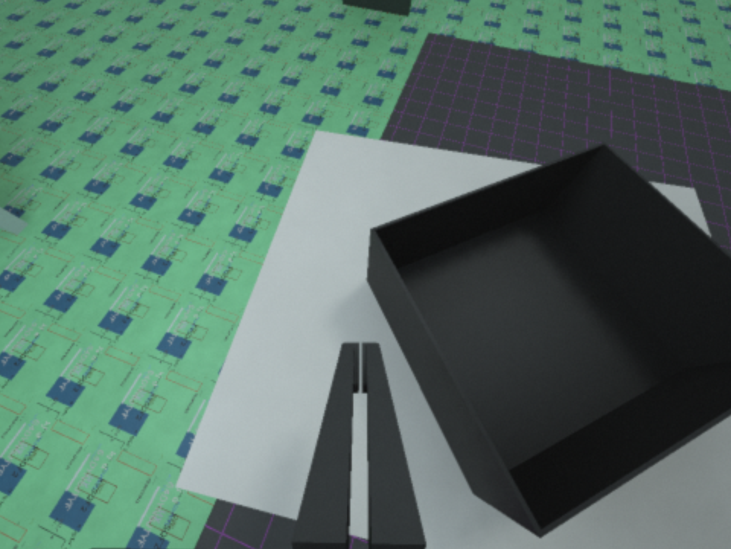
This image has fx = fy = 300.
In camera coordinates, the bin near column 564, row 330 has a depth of 0.26 meters.
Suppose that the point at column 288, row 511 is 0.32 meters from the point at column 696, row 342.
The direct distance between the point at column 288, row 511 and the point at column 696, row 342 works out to 0.32 meters.
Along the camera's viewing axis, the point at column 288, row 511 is 0.2 meters out.
